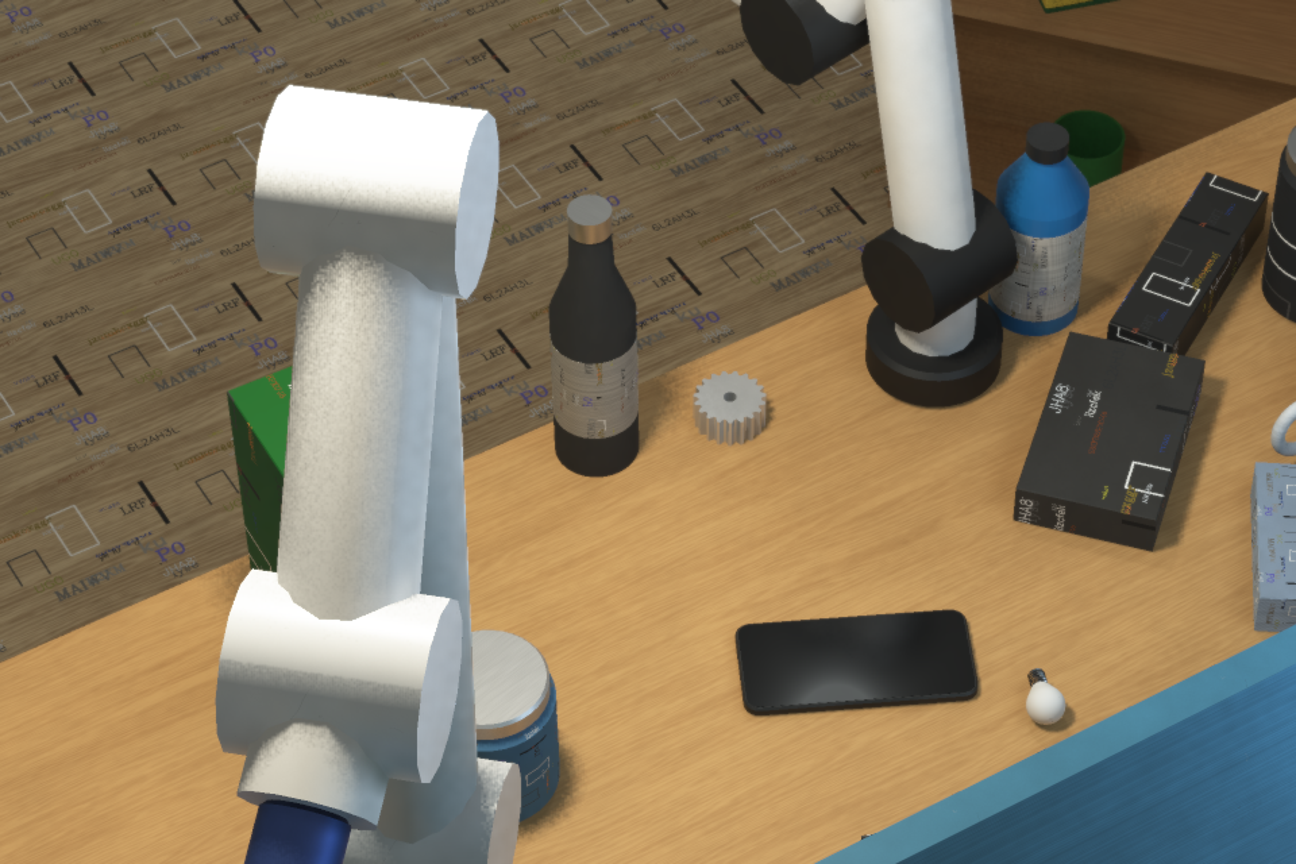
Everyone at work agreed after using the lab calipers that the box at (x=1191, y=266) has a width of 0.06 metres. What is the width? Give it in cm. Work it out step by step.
True size = 6.0 cm (from the question)
No estimate is needed, so the answer is 6.0 cm.
